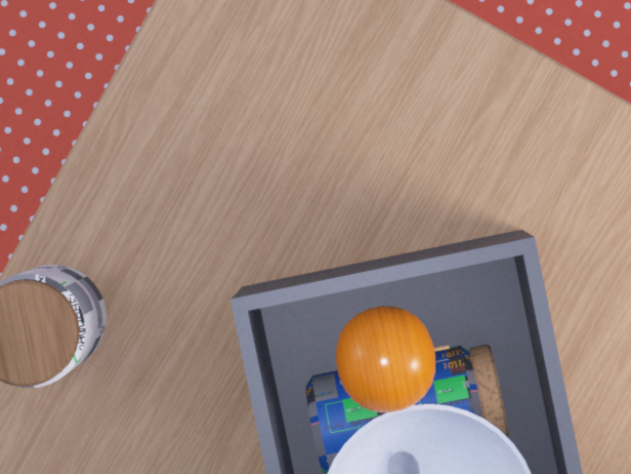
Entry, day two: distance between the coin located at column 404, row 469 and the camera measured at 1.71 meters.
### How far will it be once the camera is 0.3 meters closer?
1.41 meters

